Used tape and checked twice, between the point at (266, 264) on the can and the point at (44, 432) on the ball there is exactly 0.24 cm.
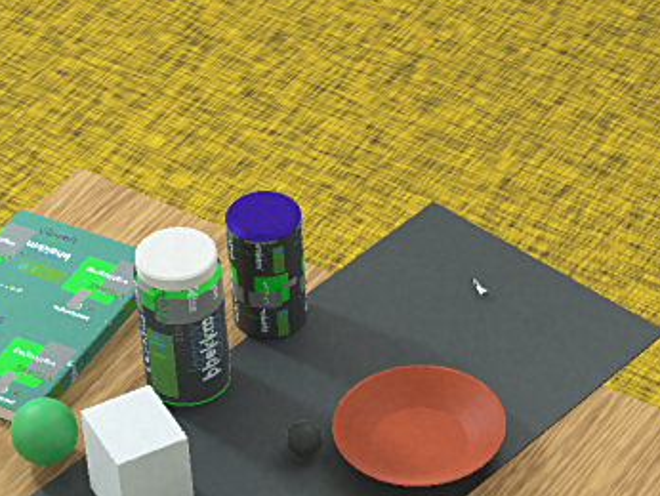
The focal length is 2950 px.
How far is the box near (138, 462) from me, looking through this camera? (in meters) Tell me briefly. Close to 2.37 m.
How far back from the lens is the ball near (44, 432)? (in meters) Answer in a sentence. I'd estimate 2.45 m.
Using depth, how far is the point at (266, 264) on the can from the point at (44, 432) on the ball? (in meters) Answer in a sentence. 0.24 cm can't be right. It looks like about 0.24 m.
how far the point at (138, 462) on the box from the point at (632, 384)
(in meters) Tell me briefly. About 1.2 m, straight-line.
